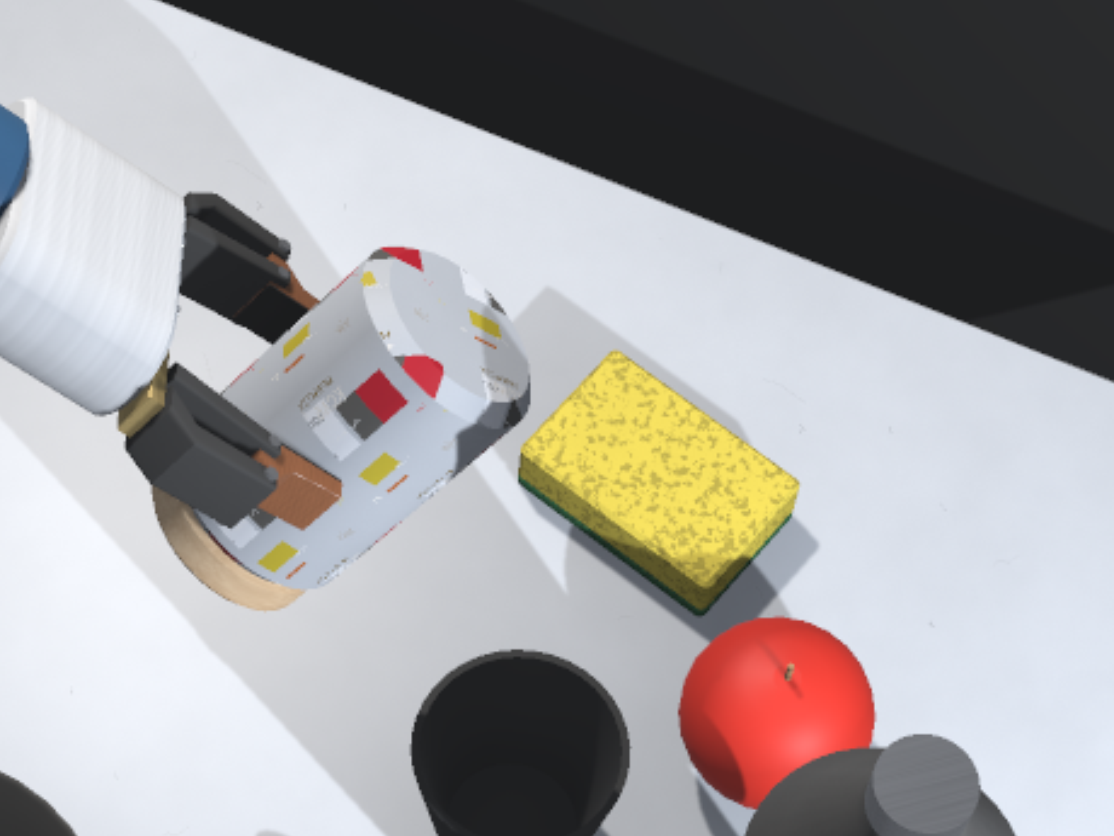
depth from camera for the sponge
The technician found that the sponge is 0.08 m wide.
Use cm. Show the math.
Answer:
Actual size = 8.0 cm (as stated)
Endpoints: (606, 549), (706, 415)
Apparent size = √((706 − 606)² + (549 − 415)²) = 167 px
Focal length ≈ 3120 px
Depth = focal length × actual size / apparent size = 3120 × 8.0 / 167 = 149.5 cm
